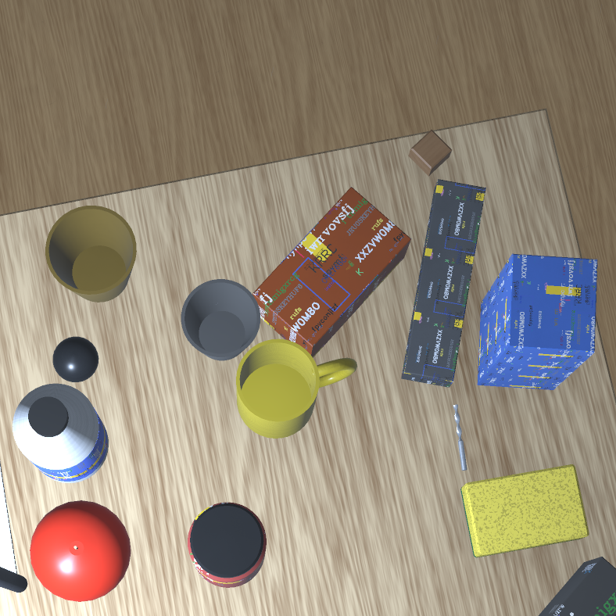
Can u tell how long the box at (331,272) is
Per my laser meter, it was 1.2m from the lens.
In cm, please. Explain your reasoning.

Distance from the camera = 120.0 cm (given)
Endpoints: (277, 331), (383, 215)
Span in the image = sqrt((383 - 277)^2 + (331 - 215)^2) = 157 px
Focal length ≈ 1900 px
Actual span = distance from the camera * span in the image / focal length = 120.0 * 157 / 1900 = 9.9 cm
